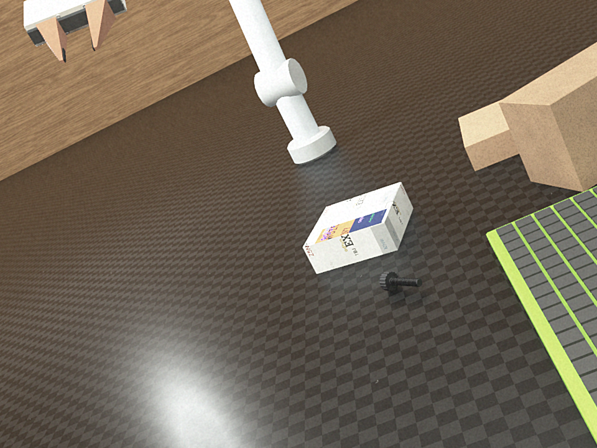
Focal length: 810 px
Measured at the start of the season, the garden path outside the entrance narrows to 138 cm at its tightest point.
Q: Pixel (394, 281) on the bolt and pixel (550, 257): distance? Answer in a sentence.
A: Taking depth into account, pixel (394, 281) on the bolt and pixel (550, 257) are 16.2 cm apart.
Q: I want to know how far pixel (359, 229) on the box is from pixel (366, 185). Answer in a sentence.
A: The direct distance between pixel (359, 229) on the box and pixel (366, 185) works out to 25.3 cm.
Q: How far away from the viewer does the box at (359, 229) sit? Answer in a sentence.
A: The distance between the lens and the box at (359, 229) is 88.4 cm.
